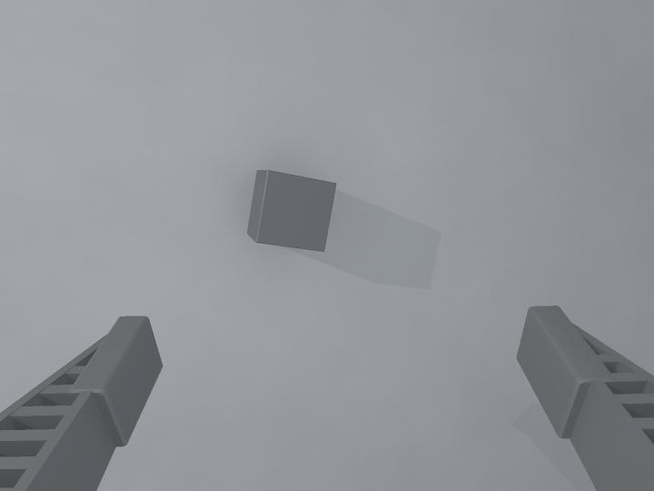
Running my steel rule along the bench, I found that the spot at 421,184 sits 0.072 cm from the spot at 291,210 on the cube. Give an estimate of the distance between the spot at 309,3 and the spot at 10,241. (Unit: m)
0.142 metres

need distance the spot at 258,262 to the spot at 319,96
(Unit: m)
0.073 metres

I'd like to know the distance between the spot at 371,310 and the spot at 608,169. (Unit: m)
0.151 metres

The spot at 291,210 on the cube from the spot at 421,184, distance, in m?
It looks closer to 0.072 metres, so I'd double-check that 0.072 cm.

